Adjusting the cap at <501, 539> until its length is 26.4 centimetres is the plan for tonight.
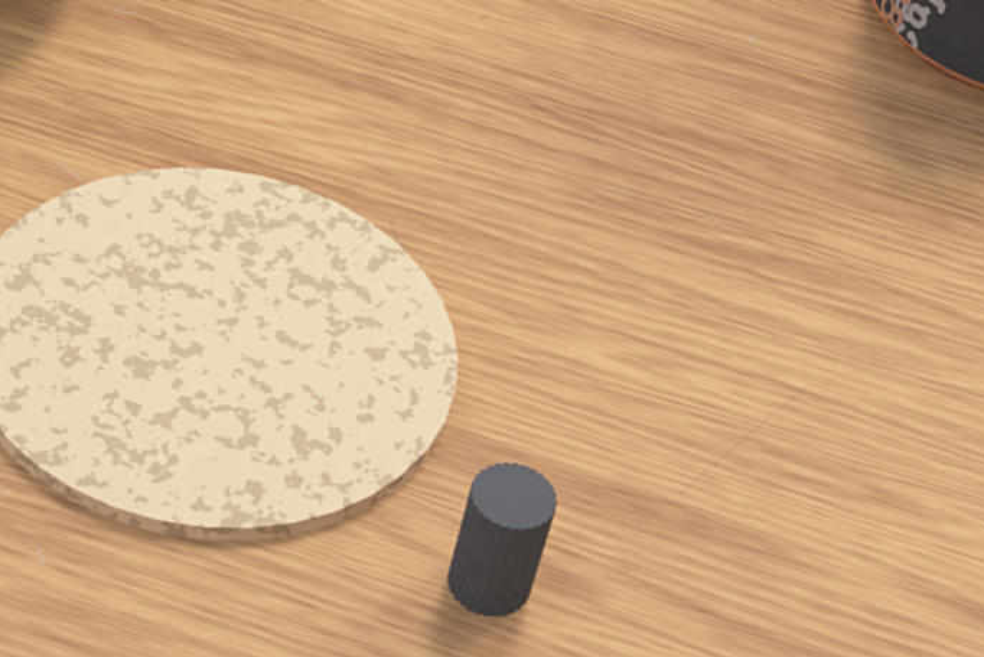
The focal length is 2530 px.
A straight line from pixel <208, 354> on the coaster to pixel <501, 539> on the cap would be 8.4 centimetres long.
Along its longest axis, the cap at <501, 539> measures 3.1 centimetres.
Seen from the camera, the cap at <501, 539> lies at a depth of 48.1 centimetres.
